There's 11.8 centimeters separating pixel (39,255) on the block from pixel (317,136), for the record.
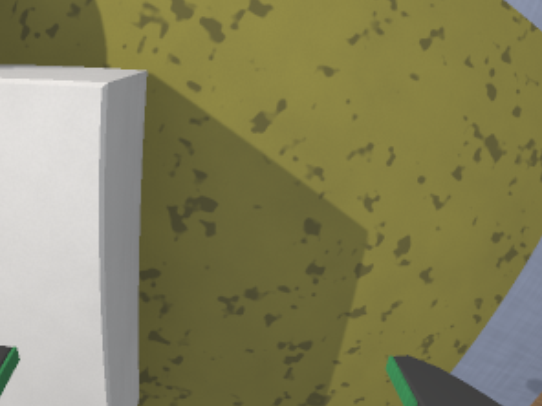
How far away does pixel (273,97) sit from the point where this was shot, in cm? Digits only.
17.6
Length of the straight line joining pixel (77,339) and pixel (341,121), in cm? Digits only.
13.1
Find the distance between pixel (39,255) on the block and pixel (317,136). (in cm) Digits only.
11.8
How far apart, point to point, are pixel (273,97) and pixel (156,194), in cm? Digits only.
6.3
